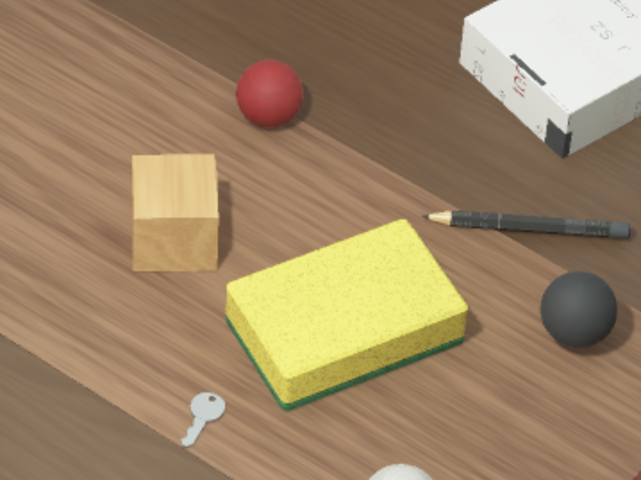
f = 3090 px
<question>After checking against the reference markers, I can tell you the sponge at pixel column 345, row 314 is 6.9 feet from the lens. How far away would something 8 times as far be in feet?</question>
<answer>55.2 feet.</answer>
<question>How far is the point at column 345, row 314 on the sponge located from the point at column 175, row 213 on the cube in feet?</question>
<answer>Roughly 0.5 feet.</answer>
